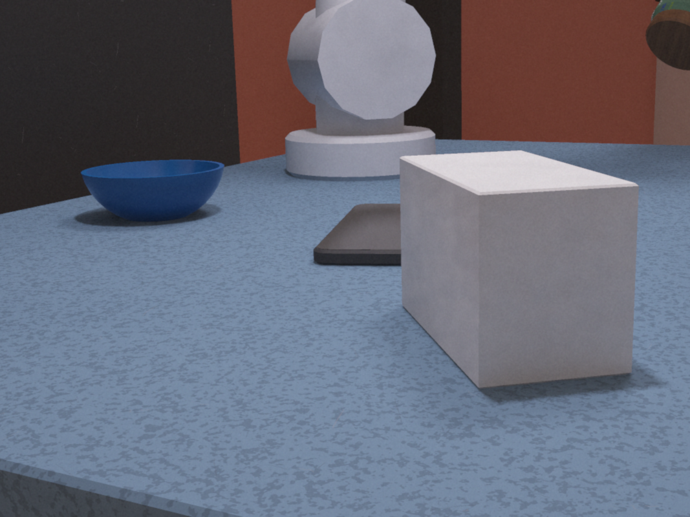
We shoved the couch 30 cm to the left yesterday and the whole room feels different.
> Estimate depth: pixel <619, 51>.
Maybe 398 cm.
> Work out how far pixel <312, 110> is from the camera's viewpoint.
Looks like 326 cm.
